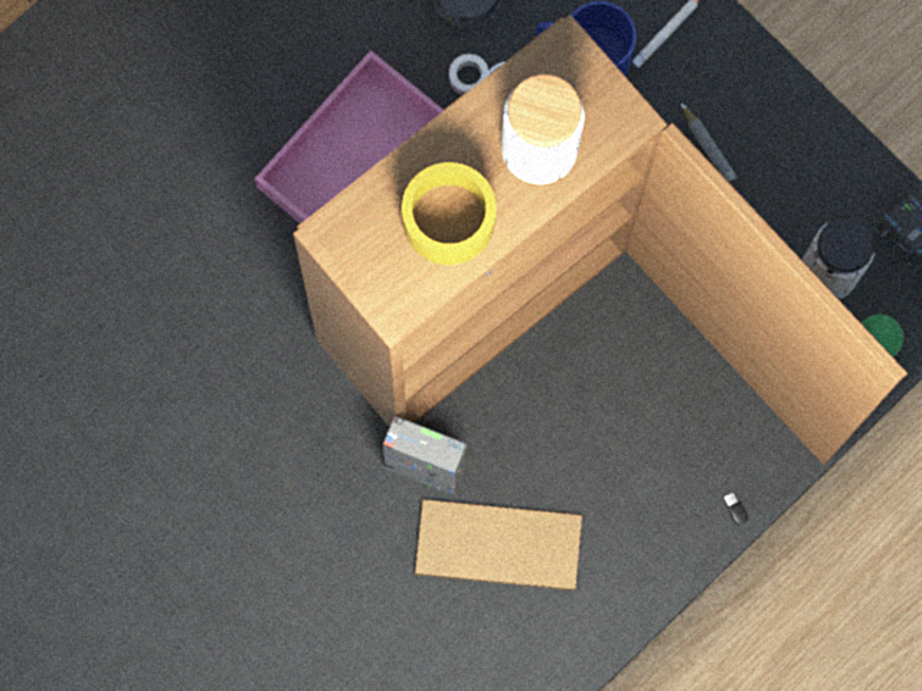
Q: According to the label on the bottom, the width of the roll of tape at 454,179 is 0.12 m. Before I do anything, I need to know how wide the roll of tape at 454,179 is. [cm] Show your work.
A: Real size = 12.0 cm, as given
No estimate is needed, so the answer is 12.0 cm.
